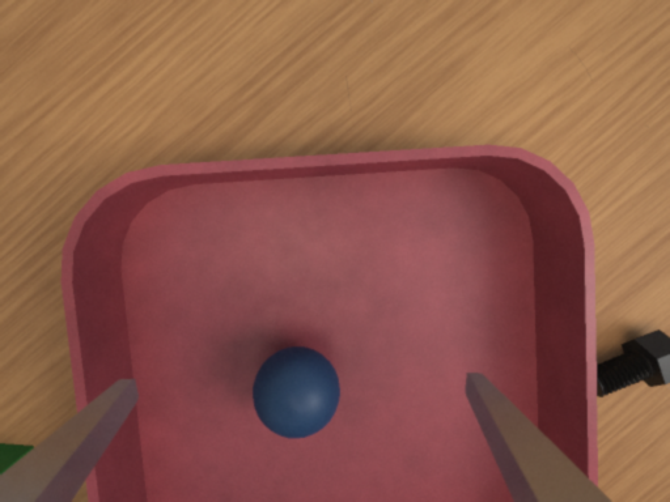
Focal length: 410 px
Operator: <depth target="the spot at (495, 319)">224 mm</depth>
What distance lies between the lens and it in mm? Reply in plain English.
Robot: That's given as 224 mm.
